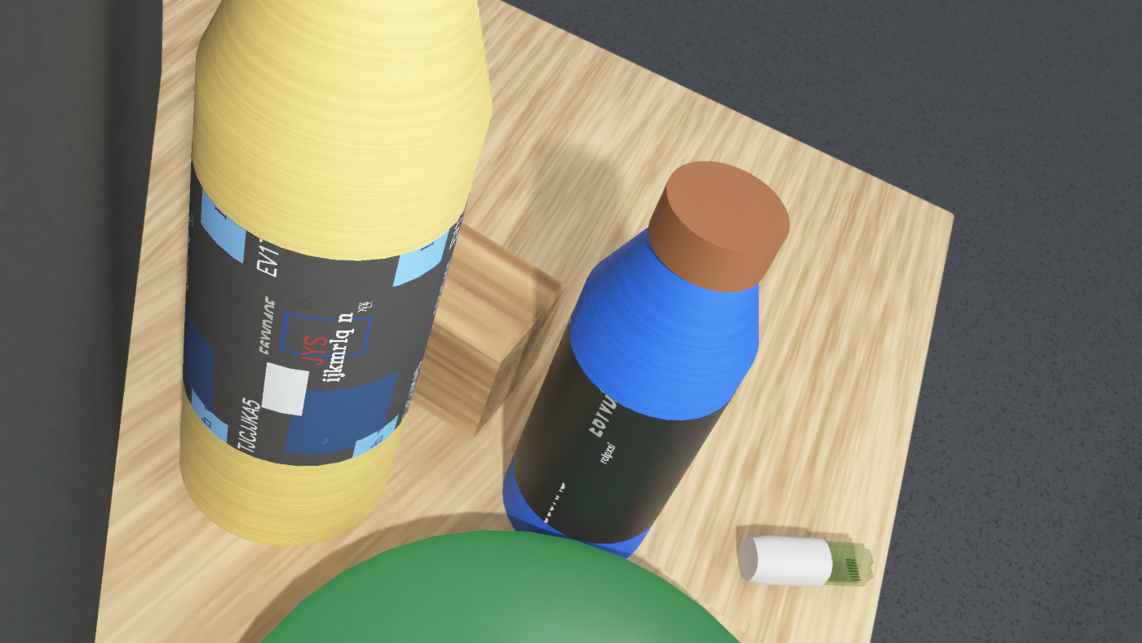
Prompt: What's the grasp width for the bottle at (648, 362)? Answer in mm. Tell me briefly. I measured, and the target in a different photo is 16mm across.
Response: Close to 45mm.

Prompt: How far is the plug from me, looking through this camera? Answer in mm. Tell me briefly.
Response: Estimated at 339mm.

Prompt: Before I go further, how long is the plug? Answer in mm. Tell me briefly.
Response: Estimated 41mm.

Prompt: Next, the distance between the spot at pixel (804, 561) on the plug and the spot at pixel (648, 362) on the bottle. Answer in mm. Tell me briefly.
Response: Close to 109mm.

